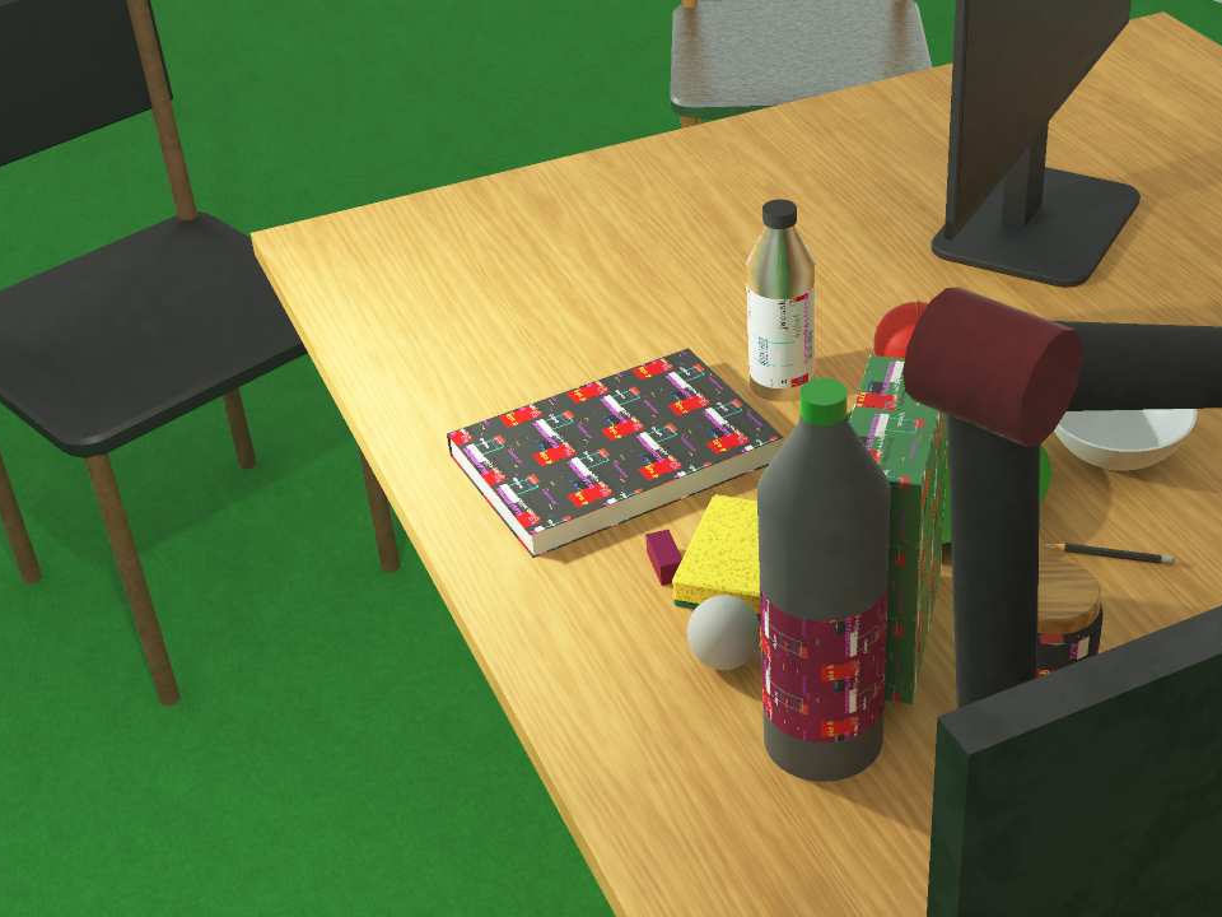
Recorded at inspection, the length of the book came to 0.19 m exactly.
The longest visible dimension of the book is 0.19 m.
